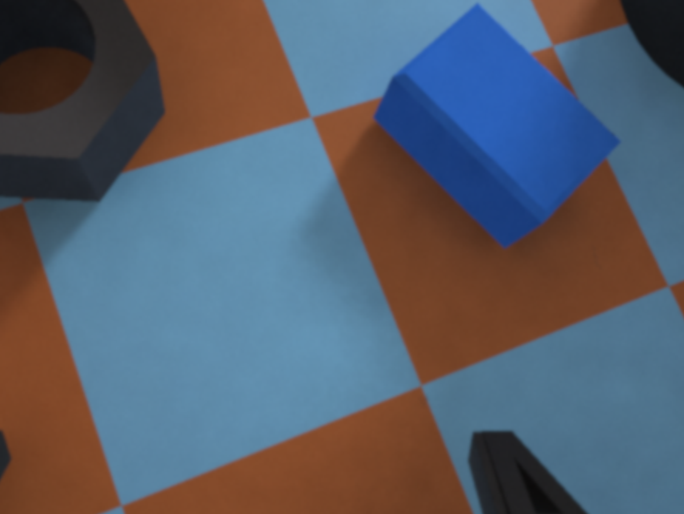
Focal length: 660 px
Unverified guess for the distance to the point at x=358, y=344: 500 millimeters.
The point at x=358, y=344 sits 104 millimeters from the camera.
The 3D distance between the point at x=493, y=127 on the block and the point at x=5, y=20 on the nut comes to 75 millimeters.
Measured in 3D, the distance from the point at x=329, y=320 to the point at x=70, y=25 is 60 millimeters.
